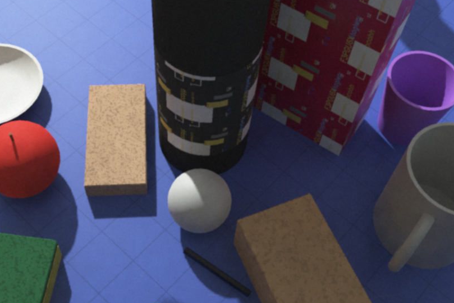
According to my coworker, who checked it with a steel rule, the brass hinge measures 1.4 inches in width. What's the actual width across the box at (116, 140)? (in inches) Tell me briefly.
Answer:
About 2.2 inches.
